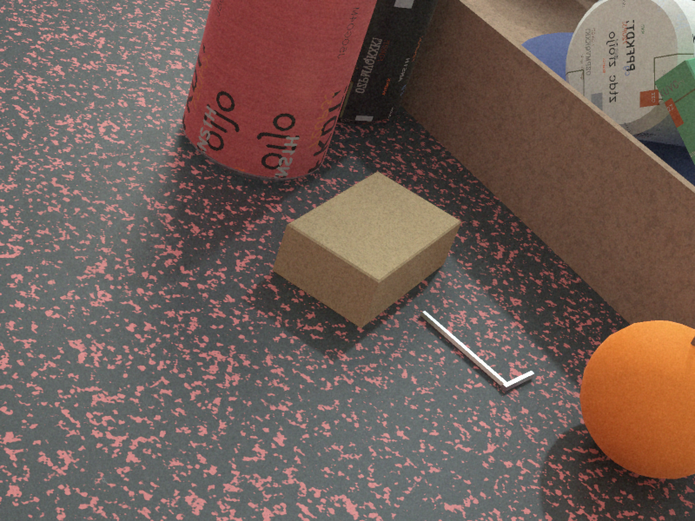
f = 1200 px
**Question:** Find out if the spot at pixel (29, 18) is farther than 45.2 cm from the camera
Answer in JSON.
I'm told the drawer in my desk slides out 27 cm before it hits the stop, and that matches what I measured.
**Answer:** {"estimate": true}

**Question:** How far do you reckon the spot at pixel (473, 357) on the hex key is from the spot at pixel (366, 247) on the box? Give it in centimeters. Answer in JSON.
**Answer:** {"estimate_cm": 6.6}

